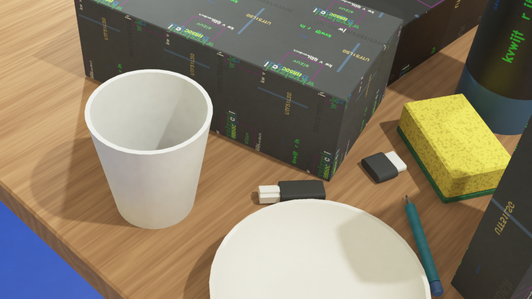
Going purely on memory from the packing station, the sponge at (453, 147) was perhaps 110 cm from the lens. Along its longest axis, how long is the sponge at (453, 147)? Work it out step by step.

Distance from the camera ≈ 53.2 cm
Edge pixels: (426, 99), (486, 194)
Apparent size = √((486 − 426)² + (194 − 99)²) = 112 px
Focal length ≈ 670 px
Physical size = distance from the camera × apparent size / focal length = 53.2 × 112 / 670 = 8.9 cm
